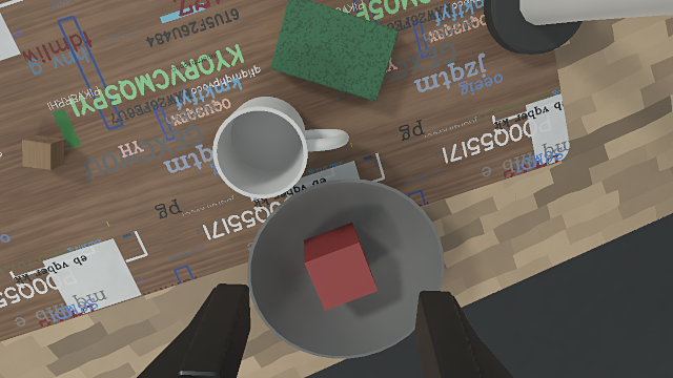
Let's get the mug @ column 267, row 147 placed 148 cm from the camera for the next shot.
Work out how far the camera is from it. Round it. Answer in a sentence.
The z-distance from the camera to the mug @ column 267, row 147 is 44 cm.
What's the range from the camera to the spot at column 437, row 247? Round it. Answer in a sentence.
Along the camera's viewing axis, the spot at column 437, row 247 is 43 cm out.
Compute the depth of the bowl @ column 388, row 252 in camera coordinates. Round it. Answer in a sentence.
Relative to the camera, the bowl @ column 388, row 252 sits at a depth of 48 cm.
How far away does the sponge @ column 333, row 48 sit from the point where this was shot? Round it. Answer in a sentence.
In camera coordinates, the sponge @ column 333, row 48 has a depth of 40 cm.
